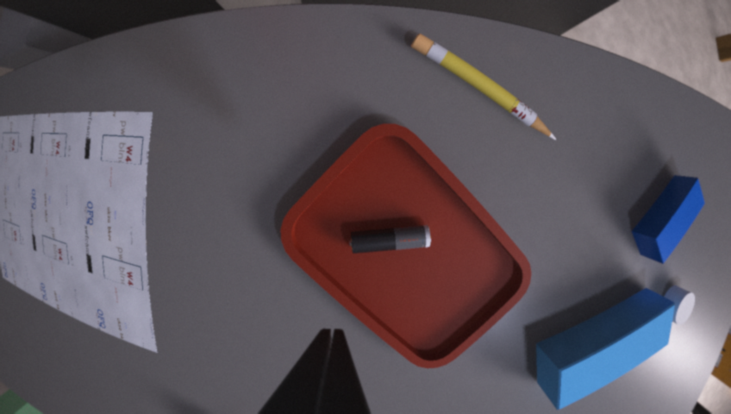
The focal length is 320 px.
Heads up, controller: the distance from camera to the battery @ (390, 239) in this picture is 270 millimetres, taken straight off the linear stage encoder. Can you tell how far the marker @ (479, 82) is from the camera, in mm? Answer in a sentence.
That's 259 millimetres.
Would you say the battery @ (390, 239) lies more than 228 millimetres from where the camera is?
Yes
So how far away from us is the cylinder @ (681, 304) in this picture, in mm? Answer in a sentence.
The camera is 274 millimetres from the cylinder @ (681, 304).
